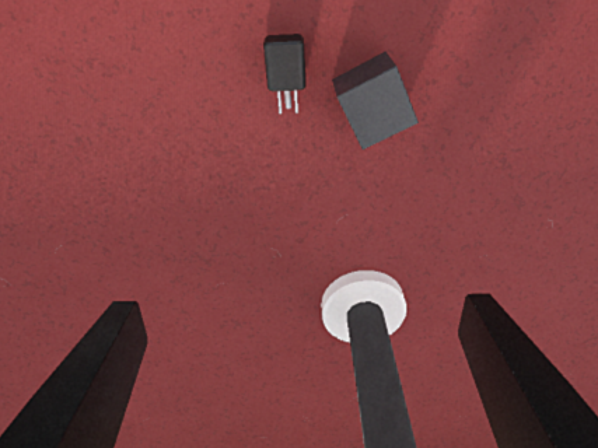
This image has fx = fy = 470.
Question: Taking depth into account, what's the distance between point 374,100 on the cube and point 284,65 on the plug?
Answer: 7 centimetres

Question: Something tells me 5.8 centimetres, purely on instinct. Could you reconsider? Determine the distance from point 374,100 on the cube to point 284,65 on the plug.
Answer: 7 centimetres

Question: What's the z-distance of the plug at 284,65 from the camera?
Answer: 34.7 centimetres

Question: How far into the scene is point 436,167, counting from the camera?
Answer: 42.5 centimetres

